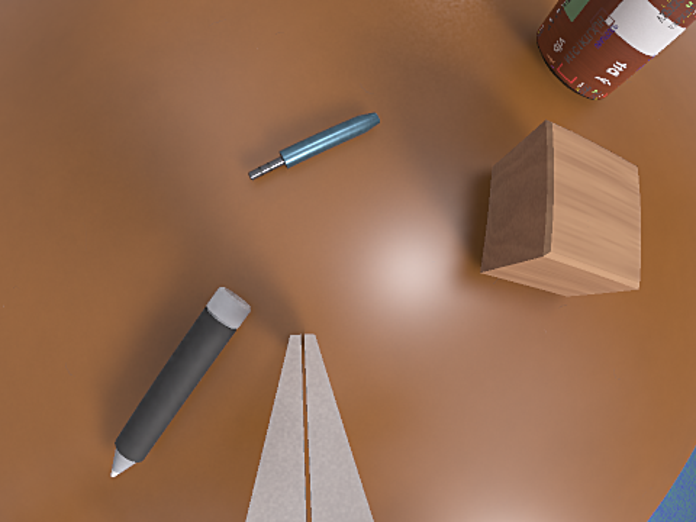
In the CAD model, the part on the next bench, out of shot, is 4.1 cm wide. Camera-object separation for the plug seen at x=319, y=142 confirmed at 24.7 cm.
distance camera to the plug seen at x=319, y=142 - 24.7 cm
